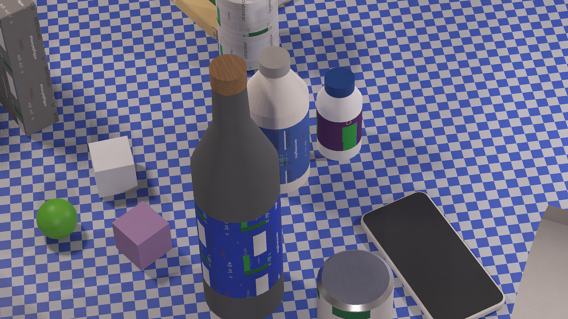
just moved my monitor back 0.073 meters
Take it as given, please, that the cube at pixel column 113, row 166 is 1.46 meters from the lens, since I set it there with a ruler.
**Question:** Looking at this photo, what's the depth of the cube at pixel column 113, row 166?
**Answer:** 1.46 meters

